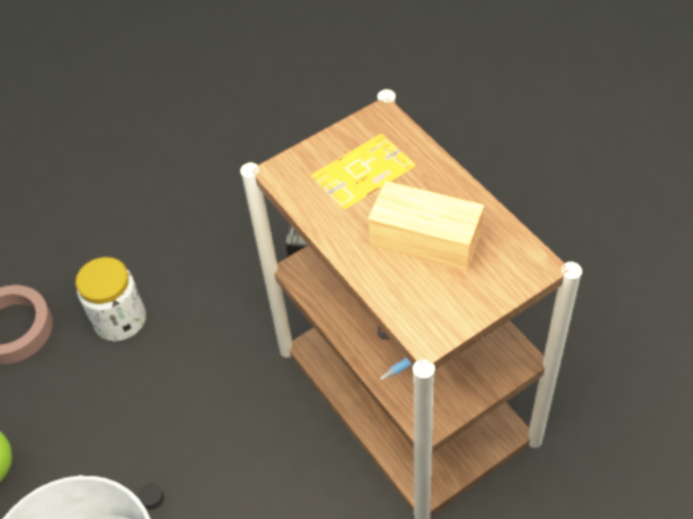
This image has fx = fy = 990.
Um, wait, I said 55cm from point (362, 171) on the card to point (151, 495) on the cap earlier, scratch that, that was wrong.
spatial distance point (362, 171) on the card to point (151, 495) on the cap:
45.3cm
